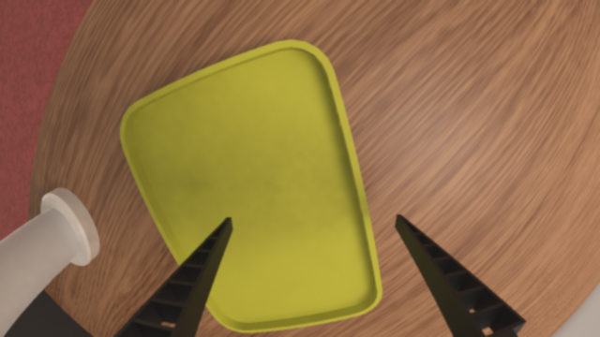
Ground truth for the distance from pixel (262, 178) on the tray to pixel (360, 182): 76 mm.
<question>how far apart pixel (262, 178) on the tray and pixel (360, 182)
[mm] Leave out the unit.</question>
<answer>76</answer>
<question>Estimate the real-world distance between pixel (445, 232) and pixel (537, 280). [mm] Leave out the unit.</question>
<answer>275</answer>
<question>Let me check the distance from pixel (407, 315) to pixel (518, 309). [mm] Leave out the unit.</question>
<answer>261</answer>
